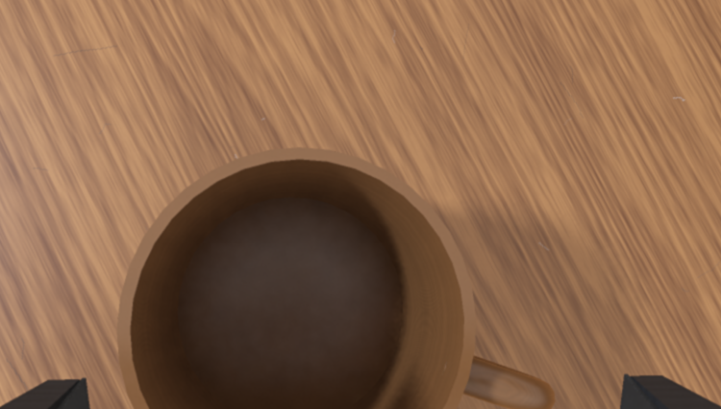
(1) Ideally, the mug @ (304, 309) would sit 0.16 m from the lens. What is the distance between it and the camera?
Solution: 0.218 m
